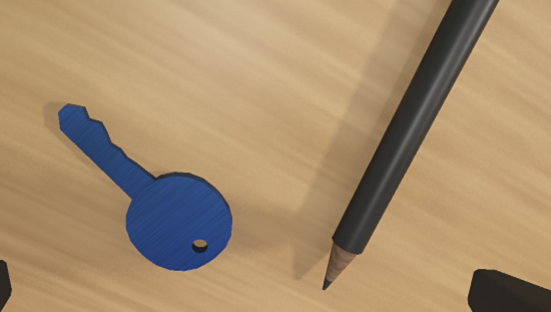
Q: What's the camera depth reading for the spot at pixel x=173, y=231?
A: 0.107 meters
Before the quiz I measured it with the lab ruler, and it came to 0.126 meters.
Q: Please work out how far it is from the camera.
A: 0.126 meters
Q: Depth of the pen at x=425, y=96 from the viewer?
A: 0.114 meters
